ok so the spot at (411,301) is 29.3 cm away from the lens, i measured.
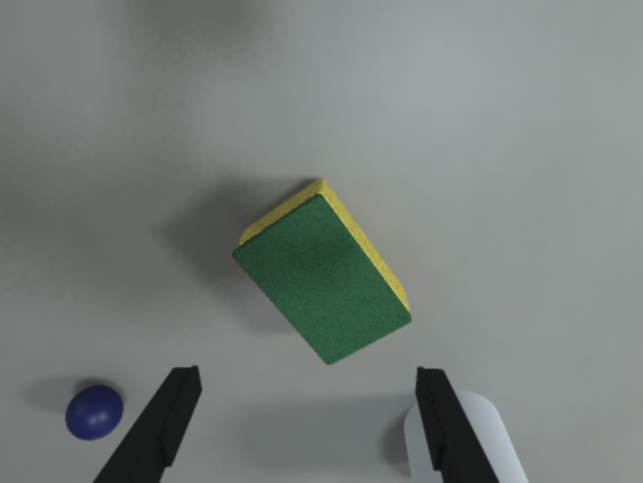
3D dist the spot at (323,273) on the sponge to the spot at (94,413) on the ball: 20.8 cm
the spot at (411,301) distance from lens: 29.3 cm
